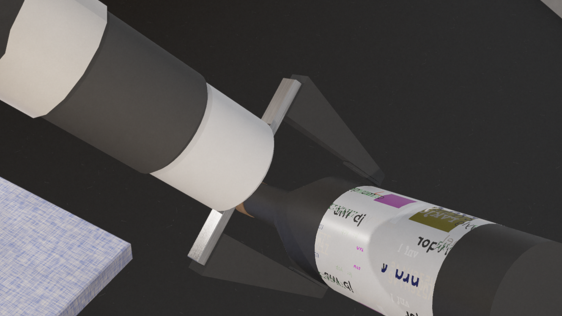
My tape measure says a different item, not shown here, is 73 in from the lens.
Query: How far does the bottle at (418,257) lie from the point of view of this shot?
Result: approx. 17.4 in
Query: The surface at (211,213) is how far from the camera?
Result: approx. 18.8 in
